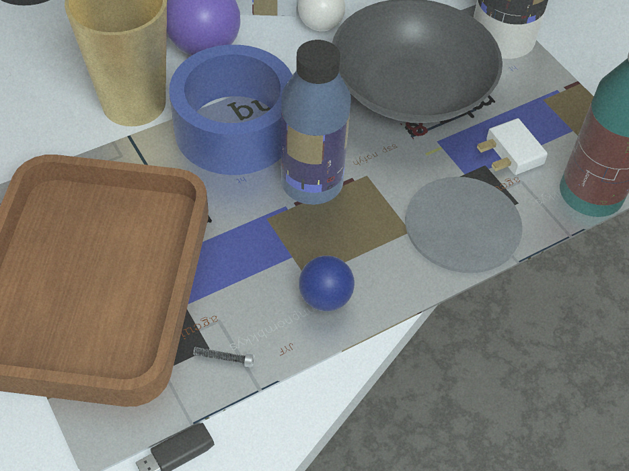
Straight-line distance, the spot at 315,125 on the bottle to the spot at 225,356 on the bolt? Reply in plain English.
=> From the spot at 315,125 on the bottle to the spot at 225,356 on the bolt it is 6.8 inches.
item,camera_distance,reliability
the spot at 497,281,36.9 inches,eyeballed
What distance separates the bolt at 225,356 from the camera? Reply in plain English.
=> The bolt at 225,356 is at a depth of 25.1 inches.
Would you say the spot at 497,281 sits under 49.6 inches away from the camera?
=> No.
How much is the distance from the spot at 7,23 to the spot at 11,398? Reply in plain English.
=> The distance from the spot at 7,23 to the spot at 11,398 is 14.9 inches.
